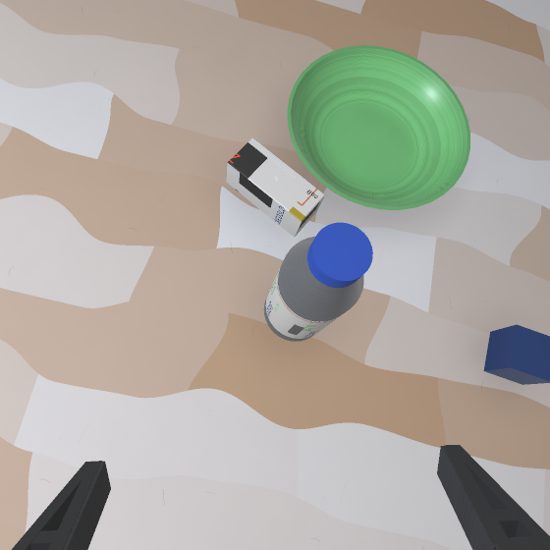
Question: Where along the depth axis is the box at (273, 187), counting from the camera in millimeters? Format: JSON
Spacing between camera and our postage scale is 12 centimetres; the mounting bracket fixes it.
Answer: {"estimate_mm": 338}

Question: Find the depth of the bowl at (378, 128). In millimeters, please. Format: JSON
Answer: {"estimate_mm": 400}

